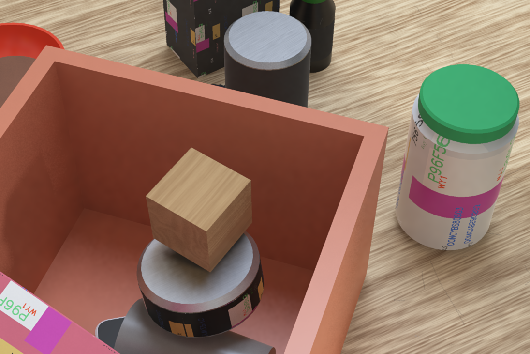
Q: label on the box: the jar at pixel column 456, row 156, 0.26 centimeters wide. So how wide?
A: 0.26 centimeters can't be right. It looks like about 7.8 centimeters.
